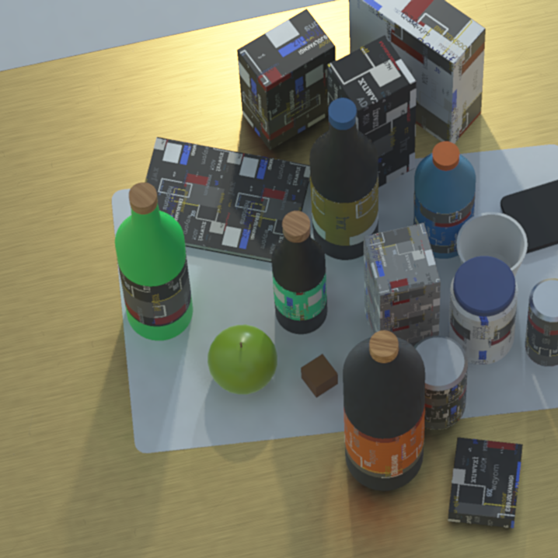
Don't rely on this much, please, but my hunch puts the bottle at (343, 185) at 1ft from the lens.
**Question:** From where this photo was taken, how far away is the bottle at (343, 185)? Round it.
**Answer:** 12ft

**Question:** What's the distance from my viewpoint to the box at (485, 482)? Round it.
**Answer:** 12ft

